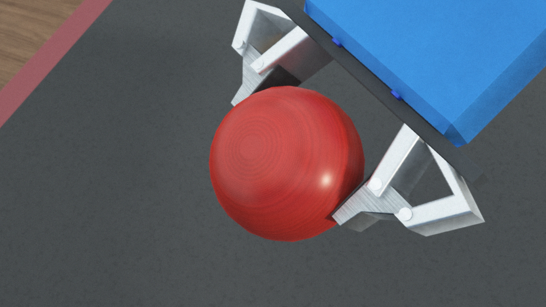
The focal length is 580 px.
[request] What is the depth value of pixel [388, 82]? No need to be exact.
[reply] approx. 8 inches
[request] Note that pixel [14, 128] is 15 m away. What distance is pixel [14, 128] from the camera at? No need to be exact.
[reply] That 15 m doesn't fit this picture. I'd estimate 15 inches.
